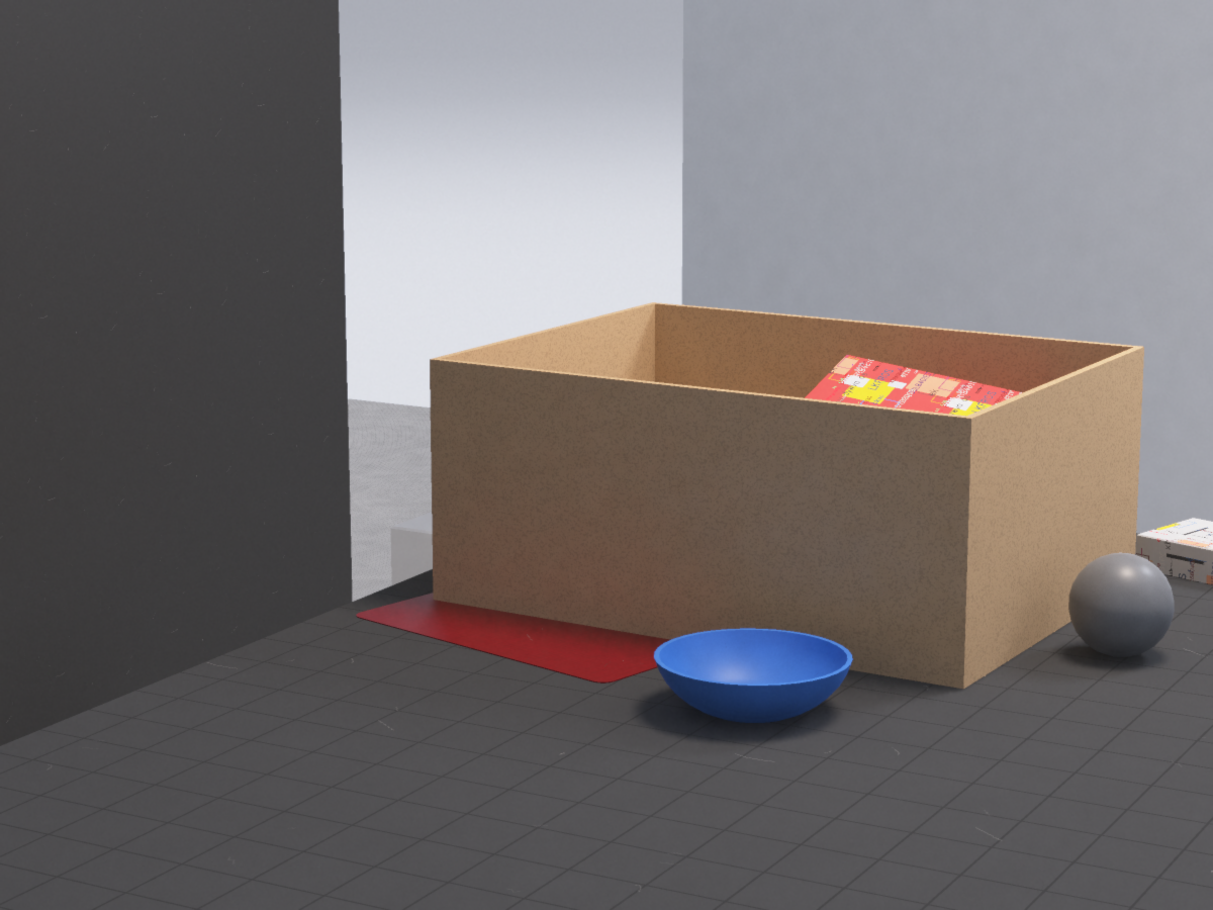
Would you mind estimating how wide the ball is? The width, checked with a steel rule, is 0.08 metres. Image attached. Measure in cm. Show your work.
Actual size: about 8.0 cm (from the question)
Answer: 8.0 cm
